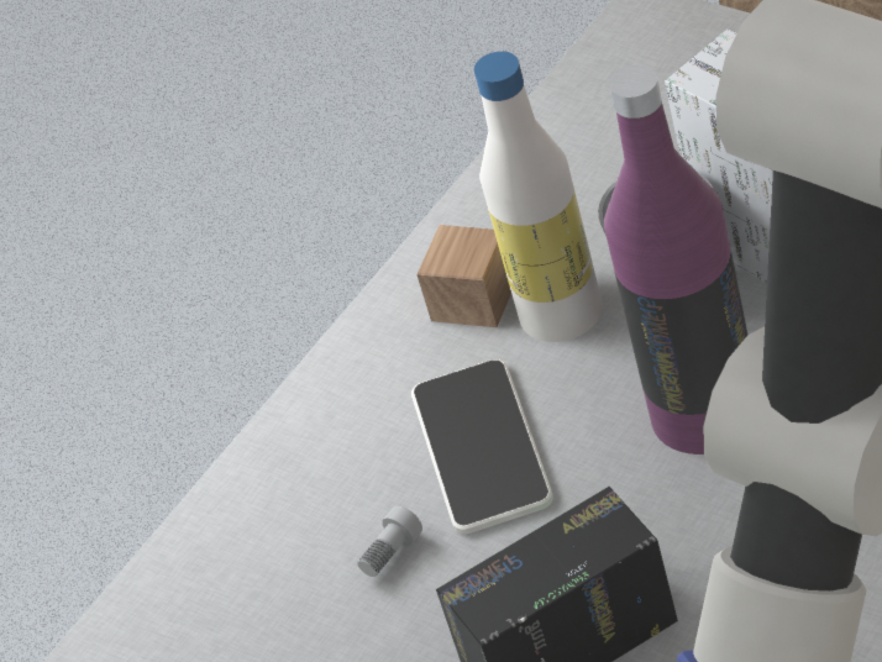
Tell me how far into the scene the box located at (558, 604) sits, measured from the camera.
Approximately 1.75 m.
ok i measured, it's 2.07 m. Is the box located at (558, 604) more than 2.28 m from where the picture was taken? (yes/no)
No.
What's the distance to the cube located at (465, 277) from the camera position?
That's 2.37 m.
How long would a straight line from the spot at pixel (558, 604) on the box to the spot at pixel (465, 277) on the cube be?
It comes to 0.39 m.
